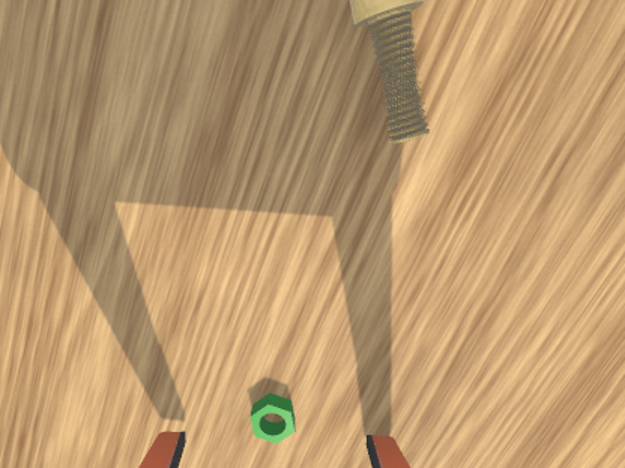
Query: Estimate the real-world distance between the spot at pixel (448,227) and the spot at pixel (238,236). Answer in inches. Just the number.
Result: 2.3
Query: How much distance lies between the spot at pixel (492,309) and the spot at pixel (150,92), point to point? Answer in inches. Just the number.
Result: 4.4
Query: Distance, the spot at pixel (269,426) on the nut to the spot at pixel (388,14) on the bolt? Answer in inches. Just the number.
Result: 4.7
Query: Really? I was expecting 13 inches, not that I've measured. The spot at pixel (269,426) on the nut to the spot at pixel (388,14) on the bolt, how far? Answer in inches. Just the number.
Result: 4.7
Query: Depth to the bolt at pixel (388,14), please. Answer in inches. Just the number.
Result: 4.4
